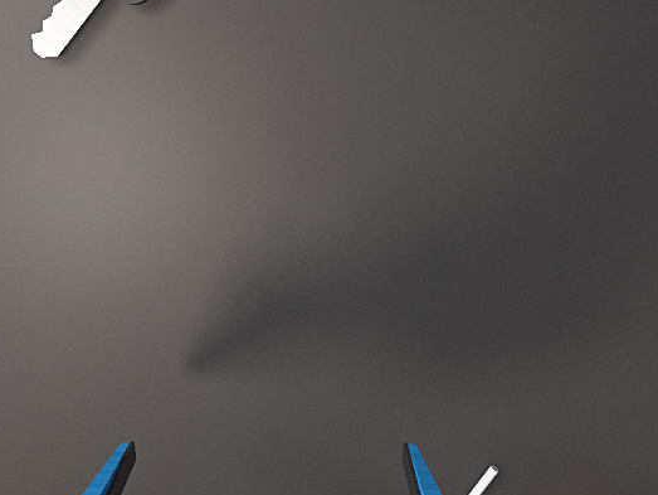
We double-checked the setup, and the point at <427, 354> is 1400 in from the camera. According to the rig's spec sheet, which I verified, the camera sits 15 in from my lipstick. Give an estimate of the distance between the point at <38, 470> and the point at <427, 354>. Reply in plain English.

They're about 5.6 in apart.

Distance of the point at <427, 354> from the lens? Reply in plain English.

1400 in can't be right. It looks like about 7.3 in.

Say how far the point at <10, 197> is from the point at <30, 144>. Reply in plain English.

Around 0.7 in.

